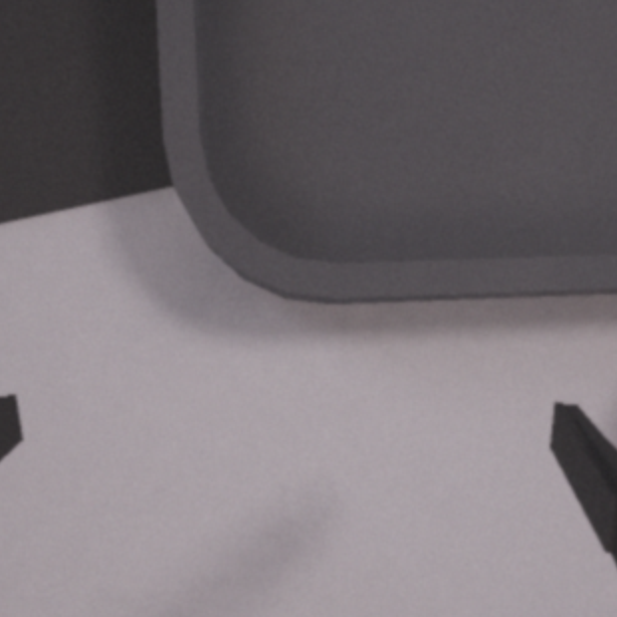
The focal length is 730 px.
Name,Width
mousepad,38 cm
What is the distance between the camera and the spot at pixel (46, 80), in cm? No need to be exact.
About 18 cm
